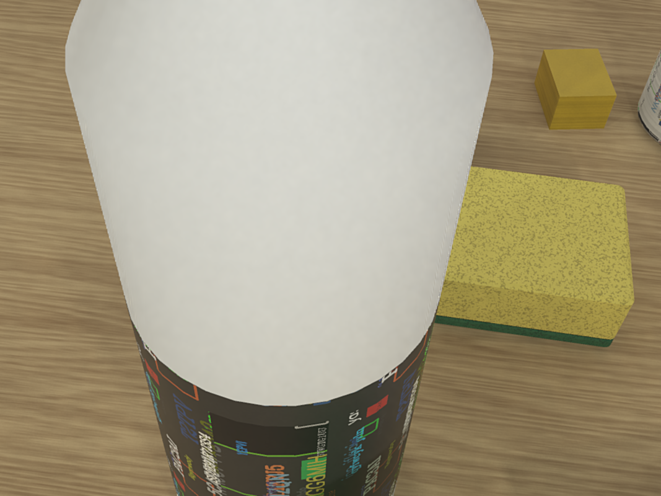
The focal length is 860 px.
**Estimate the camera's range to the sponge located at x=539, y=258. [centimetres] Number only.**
39.4

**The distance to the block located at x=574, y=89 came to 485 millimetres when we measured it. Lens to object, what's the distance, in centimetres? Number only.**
48.5

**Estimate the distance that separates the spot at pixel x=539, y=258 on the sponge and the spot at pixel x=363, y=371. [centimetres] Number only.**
20.5

